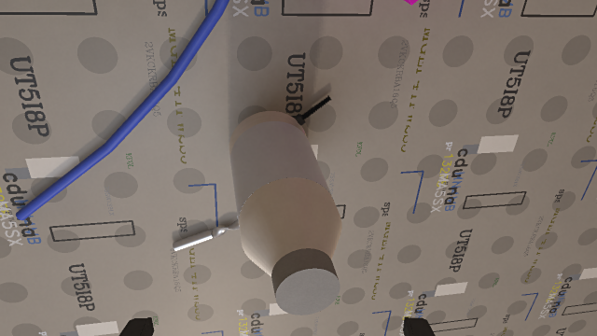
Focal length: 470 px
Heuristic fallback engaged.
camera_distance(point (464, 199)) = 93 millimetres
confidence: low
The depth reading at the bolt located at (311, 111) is 309 millimetres.
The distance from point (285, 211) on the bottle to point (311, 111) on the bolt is 101 millimetres.
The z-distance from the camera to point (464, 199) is 385 millimetres.
